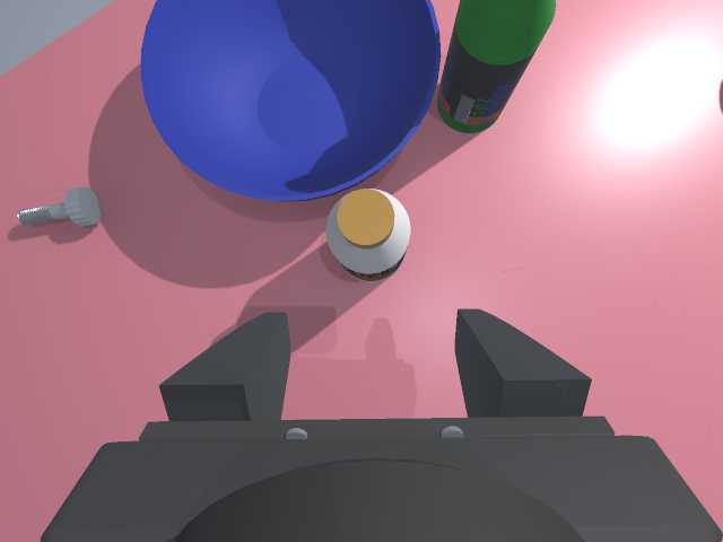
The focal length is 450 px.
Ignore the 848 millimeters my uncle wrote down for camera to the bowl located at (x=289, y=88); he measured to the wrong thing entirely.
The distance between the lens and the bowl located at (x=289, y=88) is 355 millimeters.
